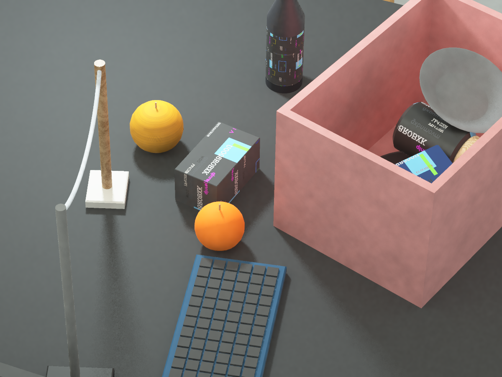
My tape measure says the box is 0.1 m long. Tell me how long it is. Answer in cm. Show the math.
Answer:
Real span = 10.0 cm (given)
So the length is 10.0 cm.
